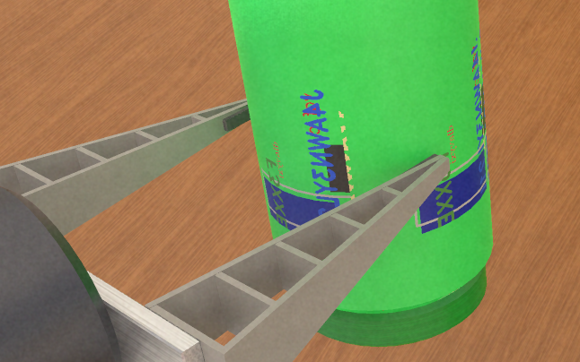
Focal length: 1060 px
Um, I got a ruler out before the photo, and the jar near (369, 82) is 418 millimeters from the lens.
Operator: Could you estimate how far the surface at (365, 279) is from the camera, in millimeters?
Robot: 464 millimeters.
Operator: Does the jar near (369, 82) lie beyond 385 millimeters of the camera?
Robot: Yes.
